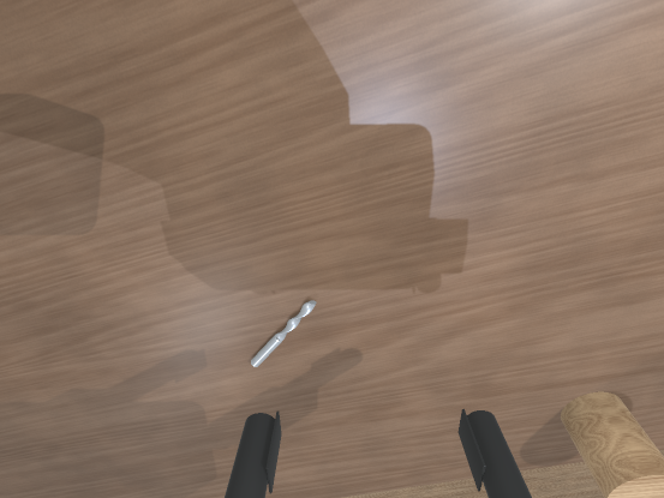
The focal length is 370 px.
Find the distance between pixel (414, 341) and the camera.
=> Roughly 227 mm from the viewpoint.
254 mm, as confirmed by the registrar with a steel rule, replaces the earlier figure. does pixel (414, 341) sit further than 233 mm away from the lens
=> yes
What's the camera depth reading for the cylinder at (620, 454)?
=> The depth is 237 mm.
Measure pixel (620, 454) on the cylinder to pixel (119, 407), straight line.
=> 360 mm
